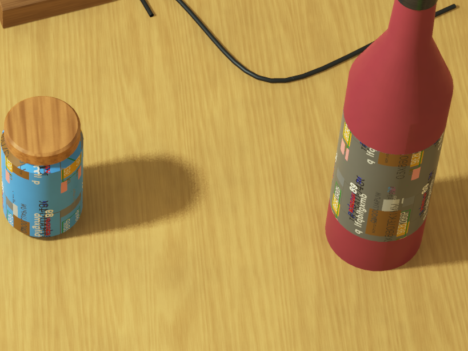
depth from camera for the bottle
roughly 1.71 m

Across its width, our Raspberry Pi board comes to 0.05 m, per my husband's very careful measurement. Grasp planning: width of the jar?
roughly 0.06 m

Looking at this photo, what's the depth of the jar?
roughly 1.78 m

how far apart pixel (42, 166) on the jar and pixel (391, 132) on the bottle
roughly 0.26 m

